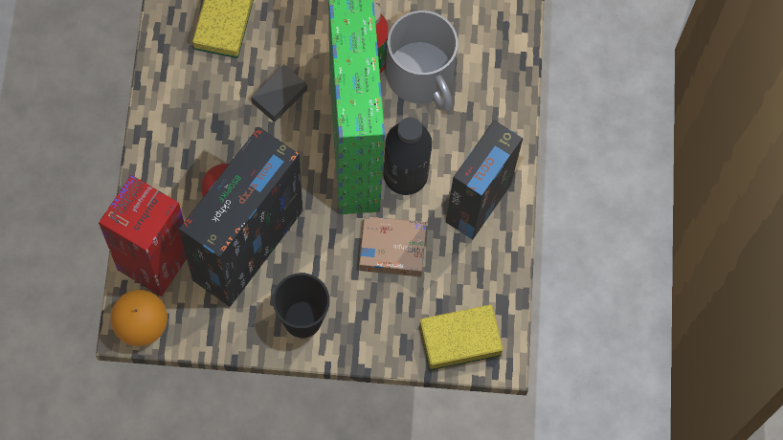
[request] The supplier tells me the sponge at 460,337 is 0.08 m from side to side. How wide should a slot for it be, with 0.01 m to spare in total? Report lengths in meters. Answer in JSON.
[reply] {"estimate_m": 0.09}
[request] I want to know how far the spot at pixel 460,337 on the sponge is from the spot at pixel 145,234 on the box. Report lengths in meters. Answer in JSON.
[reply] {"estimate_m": 0.53}
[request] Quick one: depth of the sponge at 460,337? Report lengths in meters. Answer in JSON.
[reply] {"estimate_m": 2.82}
